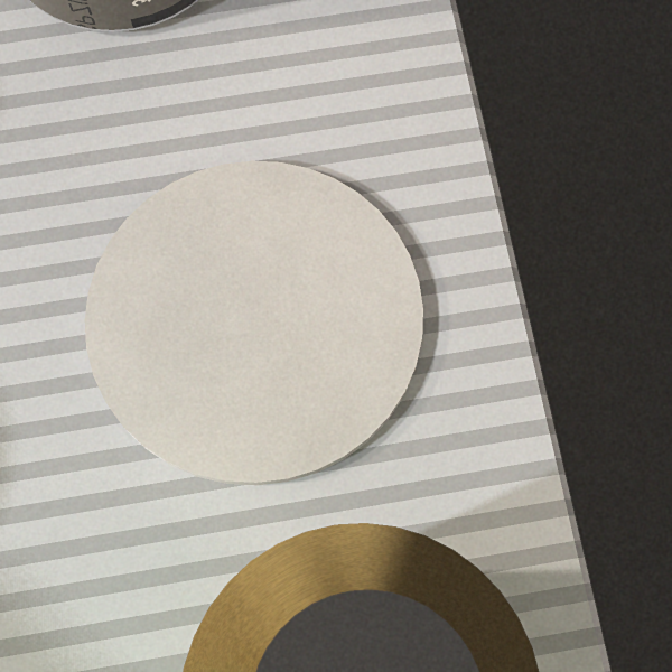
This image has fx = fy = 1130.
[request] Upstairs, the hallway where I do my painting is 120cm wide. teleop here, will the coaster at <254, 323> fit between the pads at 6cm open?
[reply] nope
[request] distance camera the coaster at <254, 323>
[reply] around 29cm
